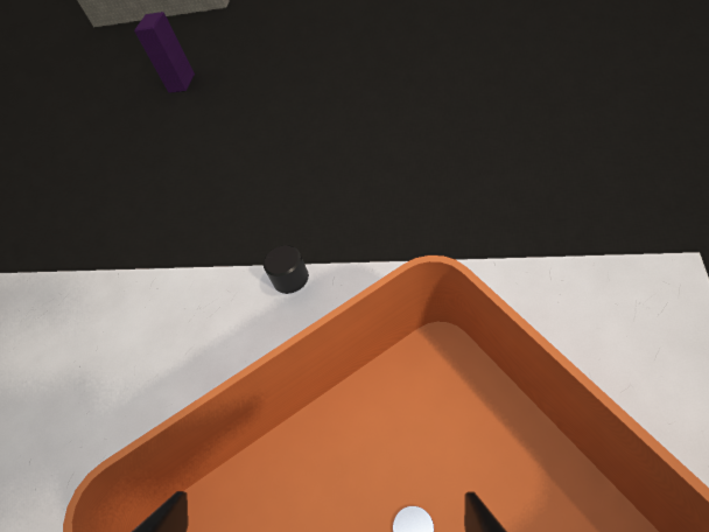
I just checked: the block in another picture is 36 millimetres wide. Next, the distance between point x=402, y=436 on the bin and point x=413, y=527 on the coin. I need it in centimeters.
4.9
